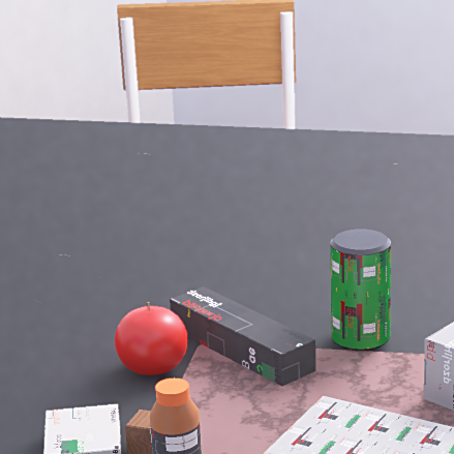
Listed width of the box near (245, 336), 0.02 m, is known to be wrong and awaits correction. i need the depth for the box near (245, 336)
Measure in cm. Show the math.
True size ~ 5.9 cm
Edges: (230, 359), (254, 311)
Size in pixels = sqrt((254 - 230)**2 + (359 - 311)**2) = 54 px
Focal length ~ 1360 px
Distance from the camera = focal length * true size / size in pixels = 1360 * 5.9 / 54 = 148.6 cm
